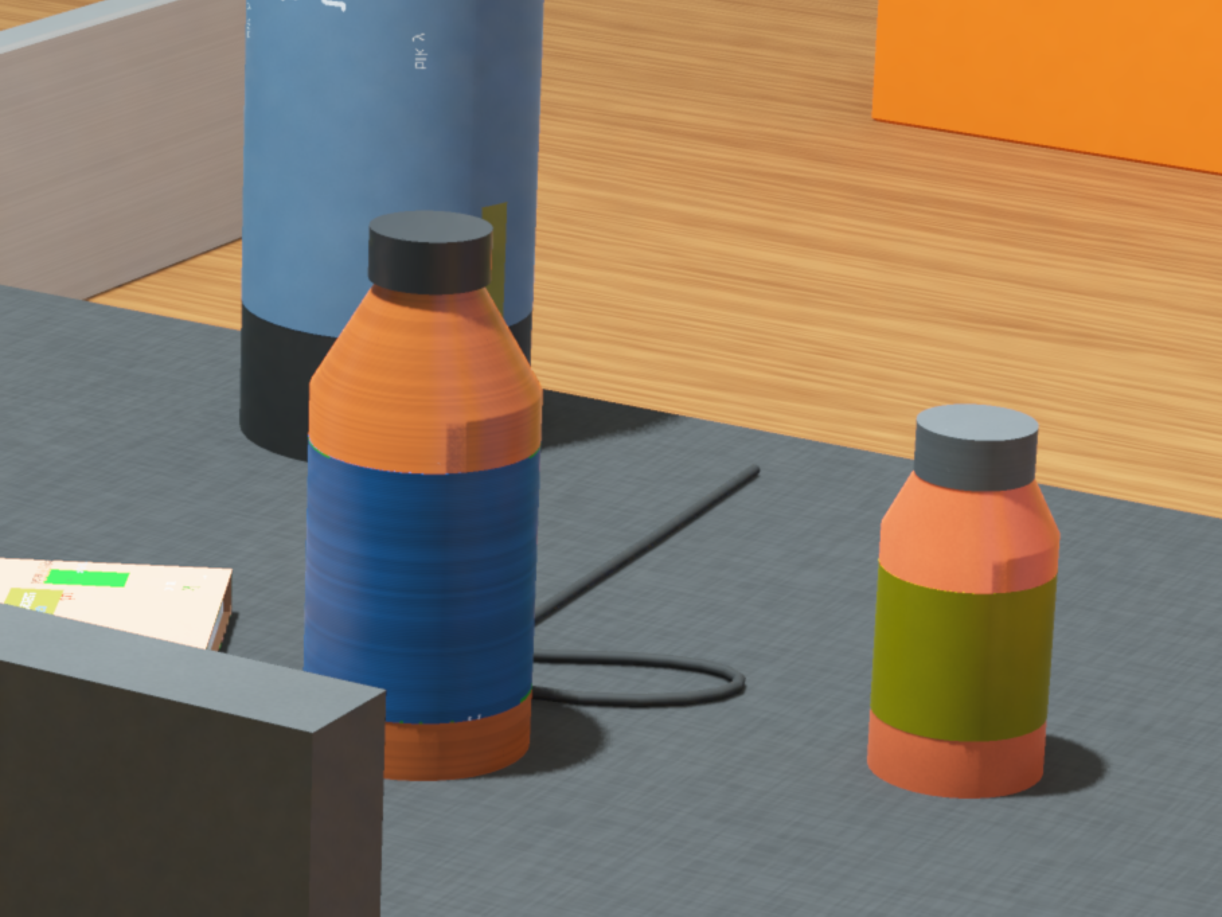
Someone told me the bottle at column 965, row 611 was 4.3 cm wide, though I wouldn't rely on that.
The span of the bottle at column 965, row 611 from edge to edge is 4.4 cm.
